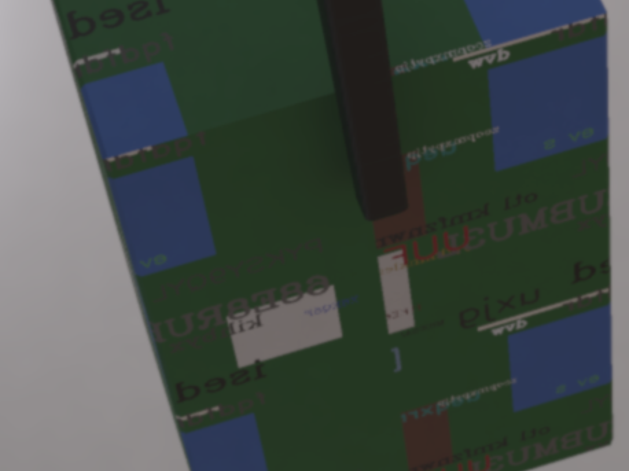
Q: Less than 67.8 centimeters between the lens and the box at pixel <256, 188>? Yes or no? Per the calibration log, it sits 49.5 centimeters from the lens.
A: yes
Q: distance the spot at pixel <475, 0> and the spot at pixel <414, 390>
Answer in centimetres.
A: about 11.5 centimeters
